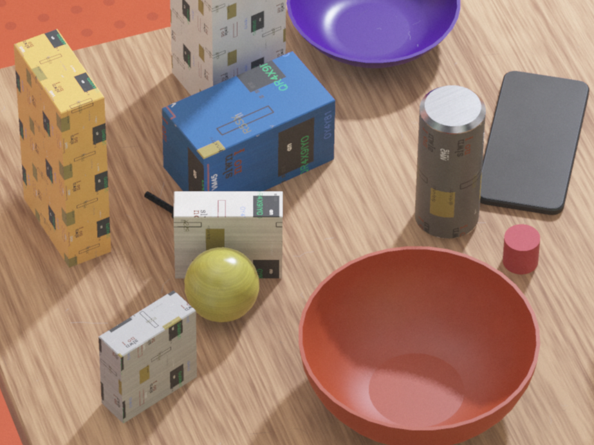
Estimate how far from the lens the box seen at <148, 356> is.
About 2.93 m.

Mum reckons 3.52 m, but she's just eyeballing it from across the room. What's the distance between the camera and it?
About 2.93 m.

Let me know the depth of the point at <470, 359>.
About 3 m.

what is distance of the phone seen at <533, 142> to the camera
About 3.16 m.

